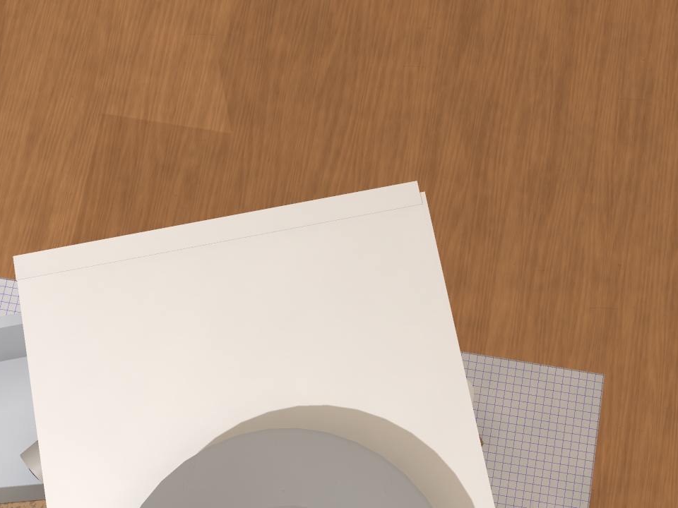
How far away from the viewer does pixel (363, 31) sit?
About 2.29m
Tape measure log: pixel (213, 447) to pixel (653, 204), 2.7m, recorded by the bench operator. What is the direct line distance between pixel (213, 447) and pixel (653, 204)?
2.7m
